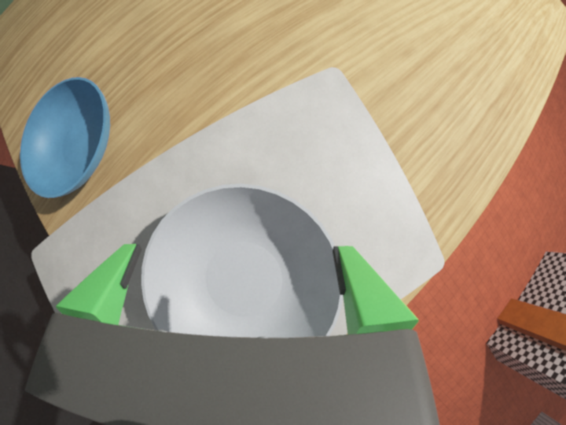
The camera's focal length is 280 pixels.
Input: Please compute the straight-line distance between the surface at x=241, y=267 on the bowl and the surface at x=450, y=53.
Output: Roughly 40.7cm.
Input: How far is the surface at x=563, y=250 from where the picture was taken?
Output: Roughly 115.3cm.
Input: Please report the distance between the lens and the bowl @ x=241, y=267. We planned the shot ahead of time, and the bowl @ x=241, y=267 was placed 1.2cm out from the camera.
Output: 1.2cm can't be right. It looks like about 28cm.
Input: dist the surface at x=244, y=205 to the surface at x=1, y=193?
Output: Roughly 89.3cm.
